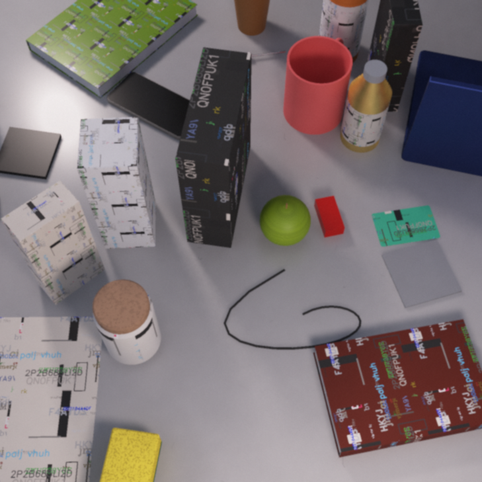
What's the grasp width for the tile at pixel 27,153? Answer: 80mm
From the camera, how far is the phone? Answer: 1073mm
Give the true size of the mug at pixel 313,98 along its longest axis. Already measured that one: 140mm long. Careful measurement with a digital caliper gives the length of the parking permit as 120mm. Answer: 140mm
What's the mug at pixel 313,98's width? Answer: 88mm
